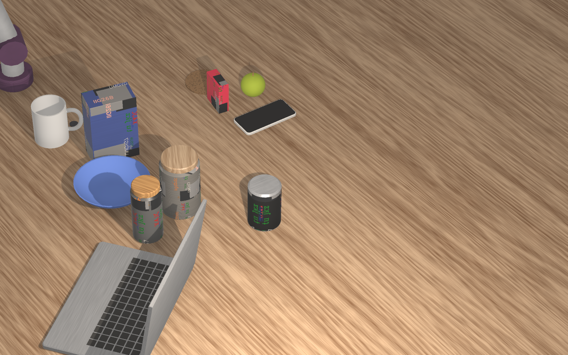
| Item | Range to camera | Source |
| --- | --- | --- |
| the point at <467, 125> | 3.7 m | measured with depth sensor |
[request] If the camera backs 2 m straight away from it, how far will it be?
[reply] It works out to 5.7 m.
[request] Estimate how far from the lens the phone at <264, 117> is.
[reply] The depth is 3.7 m.
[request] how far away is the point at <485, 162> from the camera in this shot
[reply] That's 3.6 m.
